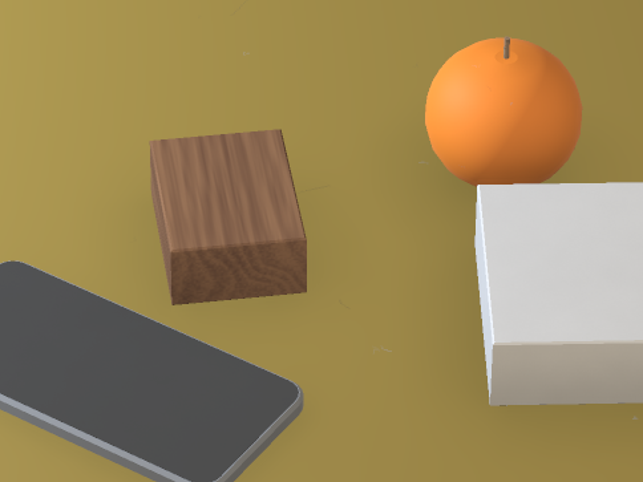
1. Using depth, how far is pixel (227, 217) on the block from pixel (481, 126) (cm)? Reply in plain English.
About 12 cm, straight-line.
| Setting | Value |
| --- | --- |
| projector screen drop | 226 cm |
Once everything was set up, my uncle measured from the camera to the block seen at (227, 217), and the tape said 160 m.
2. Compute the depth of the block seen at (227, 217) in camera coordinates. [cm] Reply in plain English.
It looks closer to 160 cm, so I'd double-check that 160 m.
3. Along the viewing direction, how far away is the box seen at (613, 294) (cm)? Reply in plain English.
156 cm or so.
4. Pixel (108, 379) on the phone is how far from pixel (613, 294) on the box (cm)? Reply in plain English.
About 21 cm apart.
